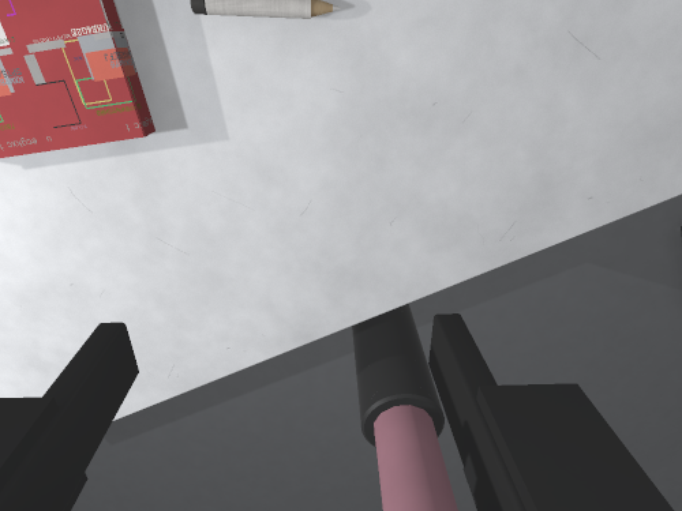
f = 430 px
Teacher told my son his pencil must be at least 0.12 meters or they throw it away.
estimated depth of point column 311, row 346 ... 1.556 meters
